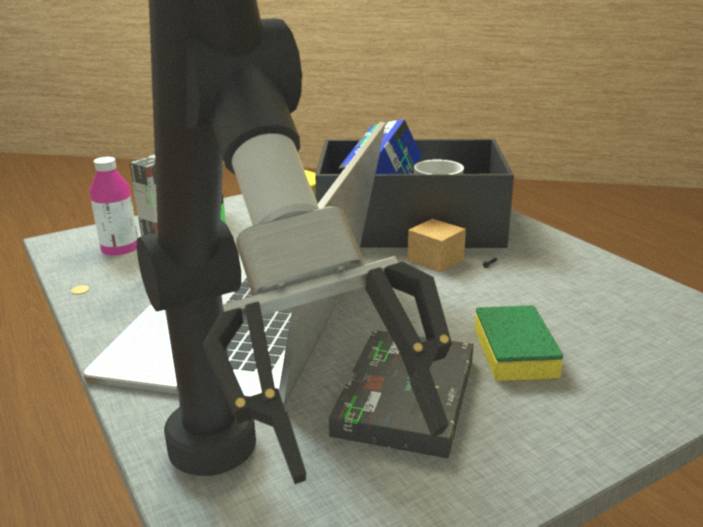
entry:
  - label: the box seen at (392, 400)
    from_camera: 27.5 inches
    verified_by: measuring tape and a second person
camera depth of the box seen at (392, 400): 27.5 inches.
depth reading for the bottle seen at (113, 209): 41.4 inches.
